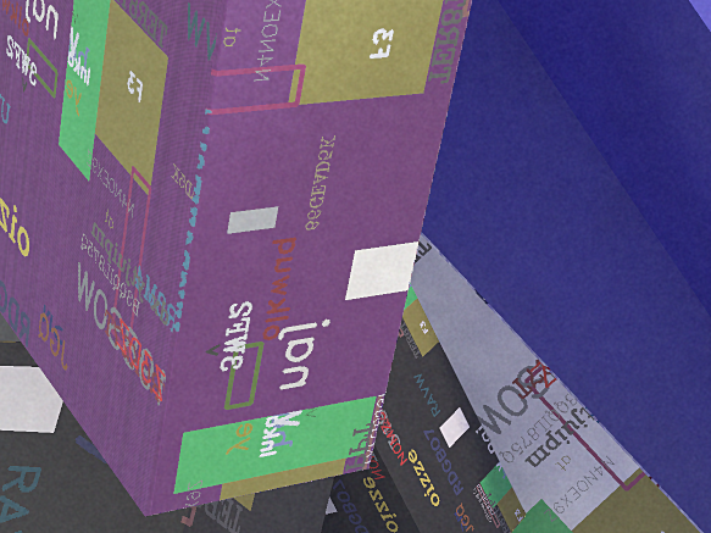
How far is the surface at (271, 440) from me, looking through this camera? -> Somewhere near 0.429 m.
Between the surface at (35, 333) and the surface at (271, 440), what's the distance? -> It's about 0.067 m.
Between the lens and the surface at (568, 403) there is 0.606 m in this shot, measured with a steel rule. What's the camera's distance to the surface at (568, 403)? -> Using the given value, 0.606 m.
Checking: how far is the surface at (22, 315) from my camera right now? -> 0.441 m.
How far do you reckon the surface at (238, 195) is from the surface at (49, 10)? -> Straight line: 0.067 m.
